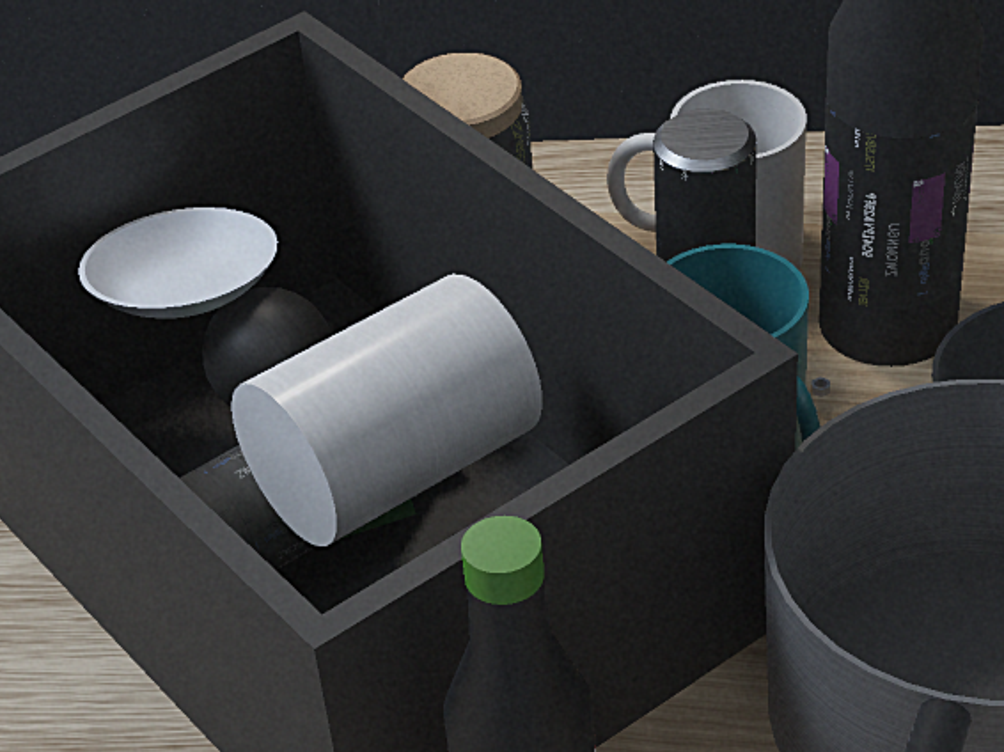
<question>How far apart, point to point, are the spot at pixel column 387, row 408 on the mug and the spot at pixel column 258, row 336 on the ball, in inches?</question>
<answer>roughly 7 inches</answer>
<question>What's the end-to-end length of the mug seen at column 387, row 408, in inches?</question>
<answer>roughly 5.2 inches</answer>
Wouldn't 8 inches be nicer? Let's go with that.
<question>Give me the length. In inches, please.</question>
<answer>roughly 5.2 inches</answer>
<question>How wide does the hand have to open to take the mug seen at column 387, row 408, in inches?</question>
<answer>roughly 3 inches</answer>
